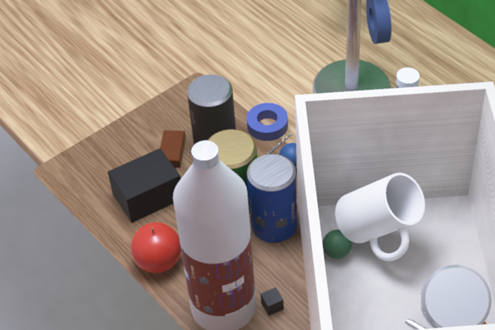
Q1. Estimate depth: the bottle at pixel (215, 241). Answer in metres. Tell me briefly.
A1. The distance between the lens and the bottle at pixel (215, 241) is 1.25 m.

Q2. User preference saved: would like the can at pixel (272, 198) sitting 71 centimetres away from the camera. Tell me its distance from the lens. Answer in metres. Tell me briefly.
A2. The distance between the lens and the can at pixel (272, 198) is 1.42 m.

